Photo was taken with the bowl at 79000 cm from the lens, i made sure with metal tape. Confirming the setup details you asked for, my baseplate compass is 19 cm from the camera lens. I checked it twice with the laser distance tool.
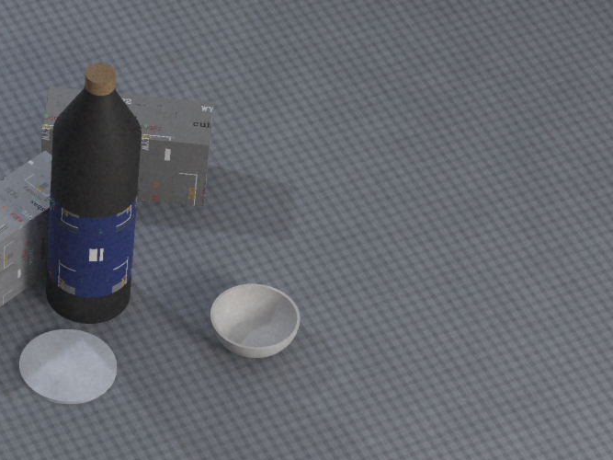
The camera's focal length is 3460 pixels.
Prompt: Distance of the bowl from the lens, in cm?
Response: I think there's been a mix-up: it looks like 358 cm, not 79000 cm.

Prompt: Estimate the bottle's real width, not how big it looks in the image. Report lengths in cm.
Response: 9 cm

